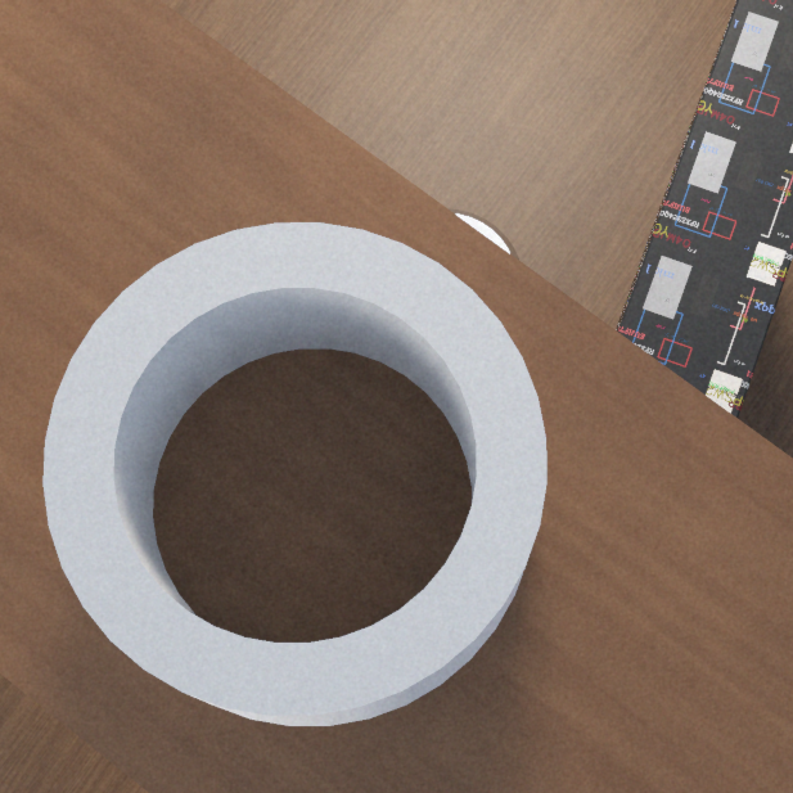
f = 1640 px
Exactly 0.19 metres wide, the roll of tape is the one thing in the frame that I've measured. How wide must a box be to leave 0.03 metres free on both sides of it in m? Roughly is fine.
0.25
